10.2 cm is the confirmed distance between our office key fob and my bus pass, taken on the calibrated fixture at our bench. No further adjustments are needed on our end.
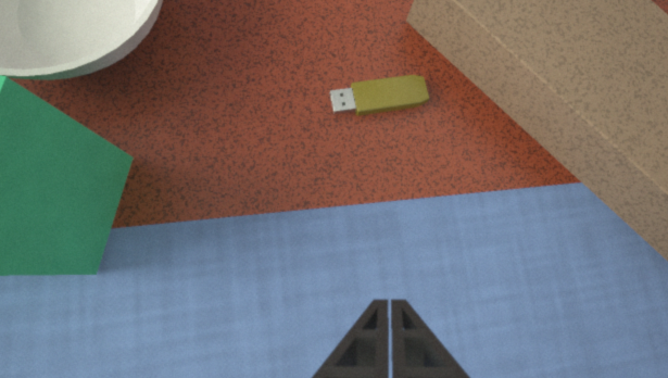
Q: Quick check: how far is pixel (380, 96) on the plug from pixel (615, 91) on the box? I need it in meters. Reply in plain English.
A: It comes to 0.117 m.
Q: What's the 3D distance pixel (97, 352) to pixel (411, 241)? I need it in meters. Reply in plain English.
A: They're about 0.15 m apart.
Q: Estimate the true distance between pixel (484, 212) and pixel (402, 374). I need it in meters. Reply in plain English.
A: It's about 0.147 m.
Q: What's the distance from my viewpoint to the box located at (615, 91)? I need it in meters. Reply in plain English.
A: The camera is 0.182 m from the box located at (615, 91).
